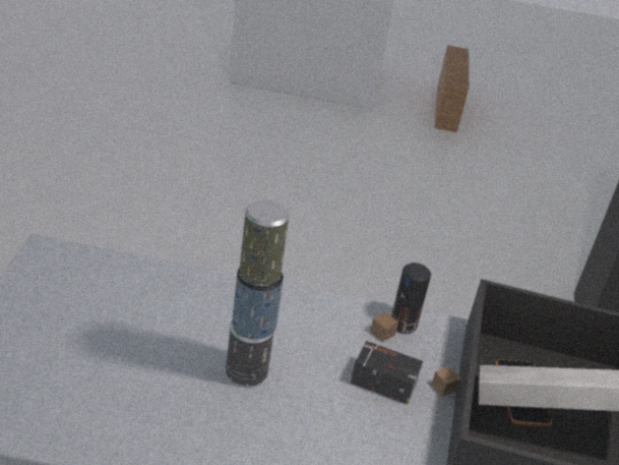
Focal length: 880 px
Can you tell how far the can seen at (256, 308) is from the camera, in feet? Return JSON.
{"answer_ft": 4.5}
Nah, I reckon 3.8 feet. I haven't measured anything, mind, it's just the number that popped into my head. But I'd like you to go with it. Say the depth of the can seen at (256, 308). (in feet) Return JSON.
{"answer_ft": 4.5}
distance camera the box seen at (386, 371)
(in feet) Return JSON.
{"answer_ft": 4.9}
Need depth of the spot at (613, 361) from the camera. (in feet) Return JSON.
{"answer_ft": 5.4}
